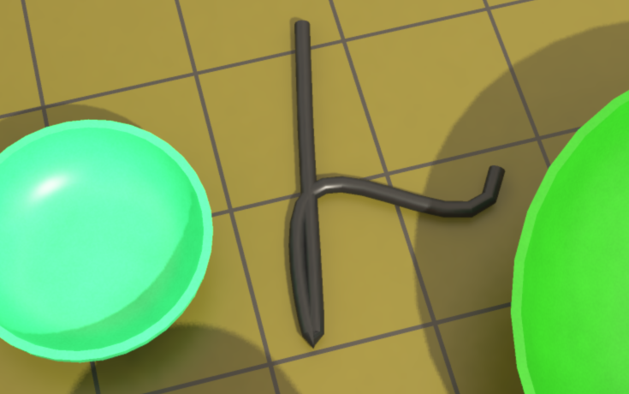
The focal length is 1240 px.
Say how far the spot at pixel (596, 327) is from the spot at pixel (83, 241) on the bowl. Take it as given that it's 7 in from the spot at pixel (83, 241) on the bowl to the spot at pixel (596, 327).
7 in
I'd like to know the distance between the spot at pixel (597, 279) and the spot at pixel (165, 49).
It comes to 7.1 in.
